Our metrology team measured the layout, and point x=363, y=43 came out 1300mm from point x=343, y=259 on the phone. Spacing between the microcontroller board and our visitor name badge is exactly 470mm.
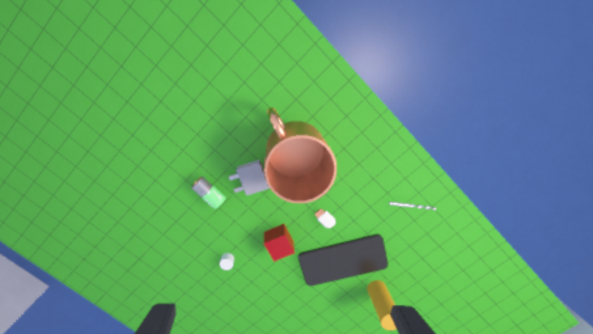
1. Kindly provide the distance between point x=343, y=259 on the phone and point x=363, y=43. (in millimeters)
1300mm.
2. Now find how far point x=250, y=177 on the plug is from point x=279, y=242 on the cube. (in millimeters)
145mm.
